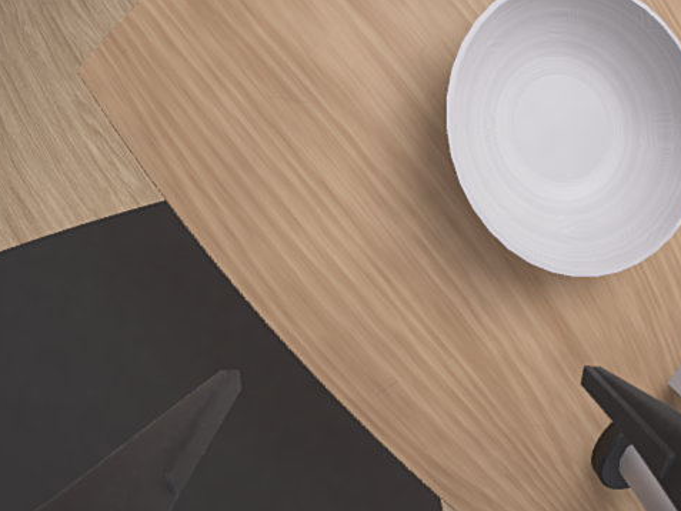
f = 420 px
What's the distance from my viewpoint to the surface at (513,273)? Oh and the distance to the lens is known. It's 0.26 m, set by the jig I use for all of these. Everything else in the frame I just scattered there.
That's 0.26 m.
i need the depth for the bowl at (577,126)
The camera is 0.229 m from the bowl at (577,126).
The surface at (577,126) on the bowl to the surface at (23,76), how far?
I get 1.666 m.
